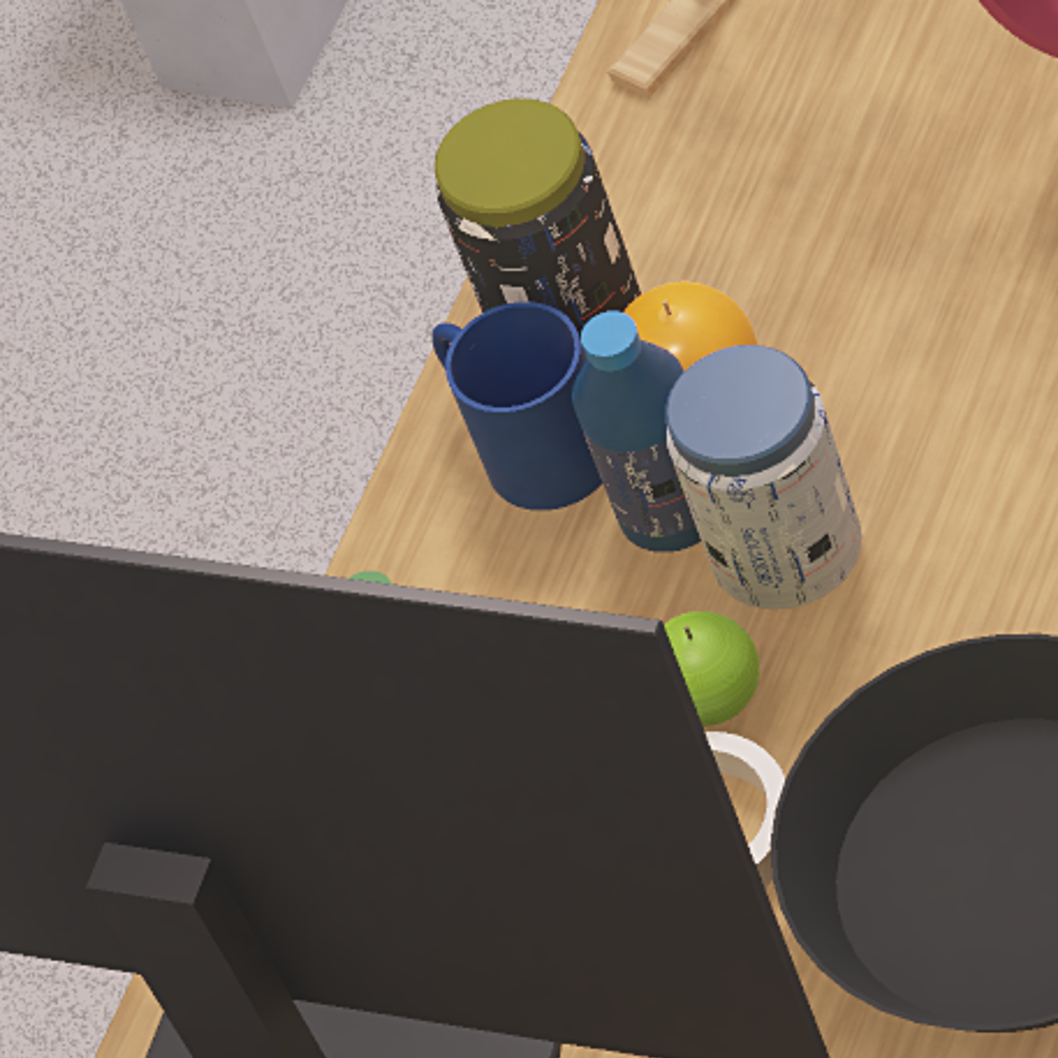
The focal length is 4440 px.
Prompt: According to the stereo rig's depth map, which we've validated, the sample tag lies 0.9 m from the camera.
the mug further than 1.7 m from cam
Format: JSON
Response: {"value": true}

